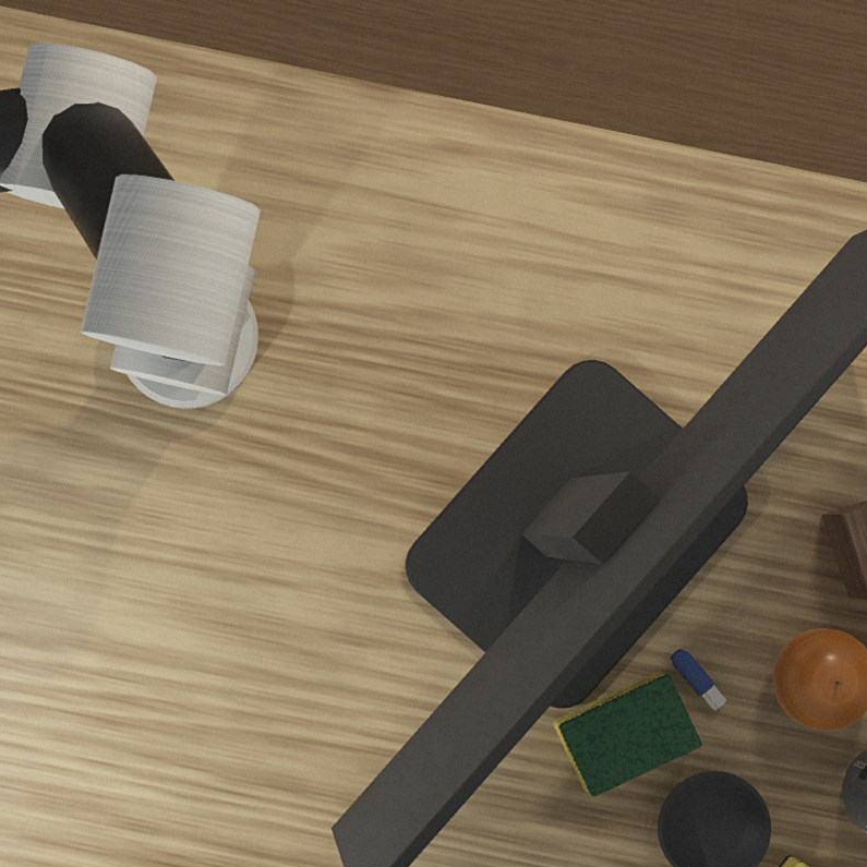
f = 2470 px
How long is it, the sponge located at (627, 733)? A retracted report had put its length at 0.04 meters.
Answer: 0.09 meters.
